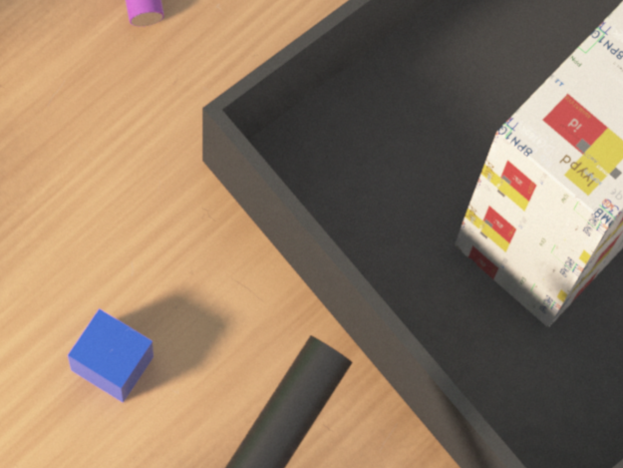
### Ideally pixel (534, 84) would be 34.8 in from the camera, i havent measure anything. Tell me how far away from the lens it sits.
43.2 in.

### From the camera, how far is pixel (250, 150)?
The camera is 39.5 in from pixel (250, 150).

